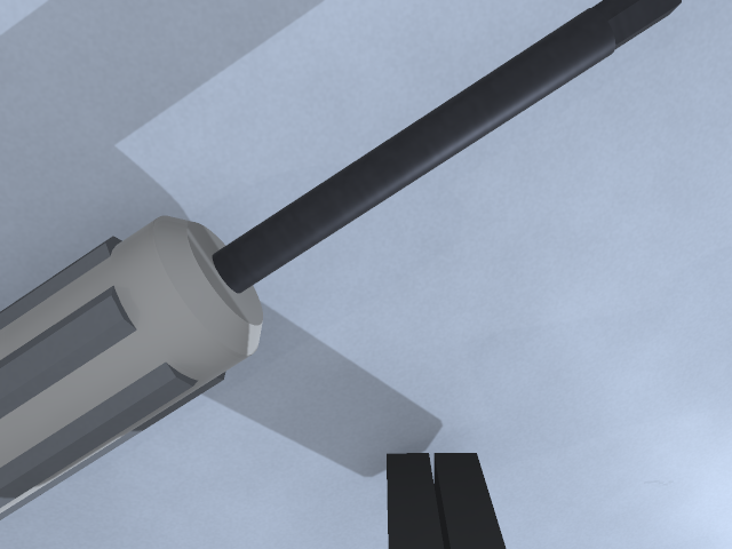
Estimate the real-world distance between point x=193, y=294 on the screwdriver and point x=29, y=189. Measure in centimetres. 3.4 cm
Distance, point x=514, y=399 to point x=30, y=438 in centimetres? 8.8 cm
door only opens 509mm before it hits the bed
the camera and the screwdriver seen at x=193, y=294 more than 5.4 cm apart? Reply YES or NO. YES
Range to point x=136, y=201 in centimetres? 8.7 cm
